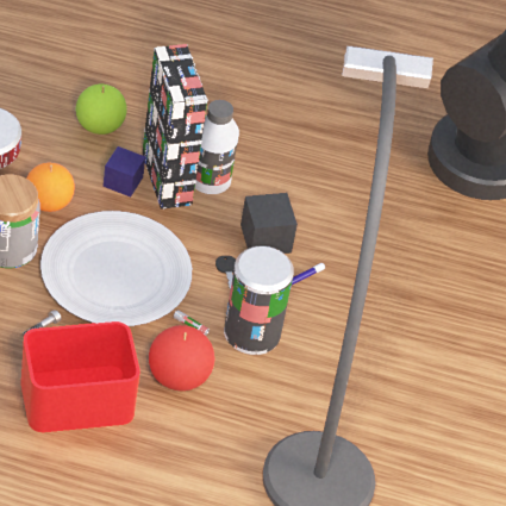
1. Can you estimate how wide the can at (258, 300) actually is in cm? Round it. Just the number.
6
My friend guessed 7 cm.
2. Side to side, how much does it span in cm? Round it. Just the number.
6
